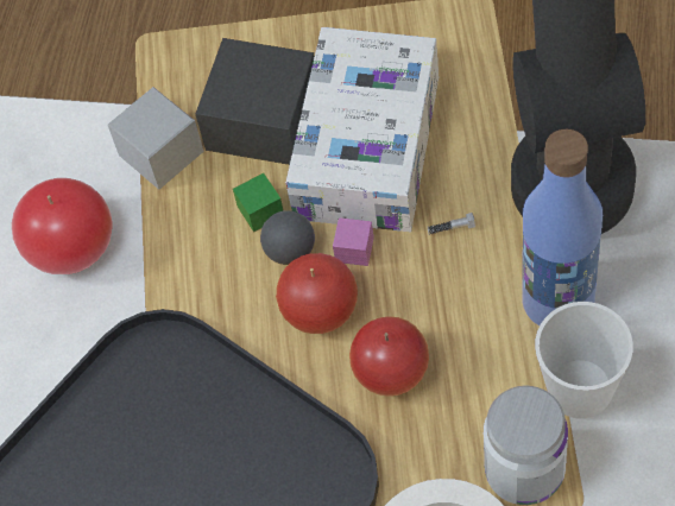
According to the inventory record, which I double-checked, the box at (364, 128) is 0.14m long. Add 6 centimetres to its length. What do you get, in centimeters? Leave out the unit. 20
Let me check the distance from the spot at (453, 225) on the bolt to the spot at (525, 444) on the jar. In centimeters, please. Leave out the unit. 21.4
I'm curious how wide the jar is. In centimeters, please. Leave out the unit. 5
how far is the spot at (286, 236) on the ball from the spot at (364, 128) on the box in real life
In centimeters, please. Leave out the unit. 9.5
